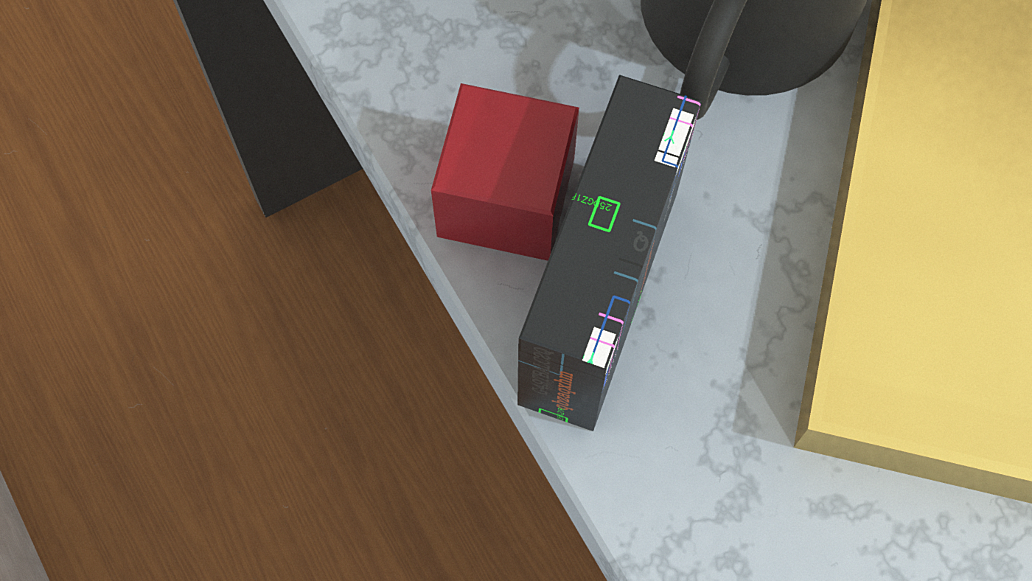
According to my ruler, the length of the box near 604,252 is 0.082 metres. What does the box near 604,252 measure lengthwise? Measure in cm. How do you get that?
True span = 8.2 cm (your figure)
Answer: 8.2 cm
